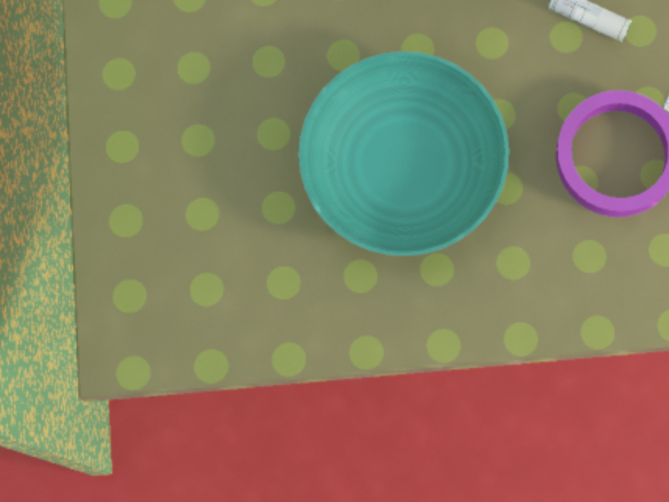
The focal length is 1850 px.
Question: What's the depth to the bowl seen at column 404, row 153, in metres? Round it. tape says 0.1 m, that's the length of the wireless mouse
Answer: 1.5 m

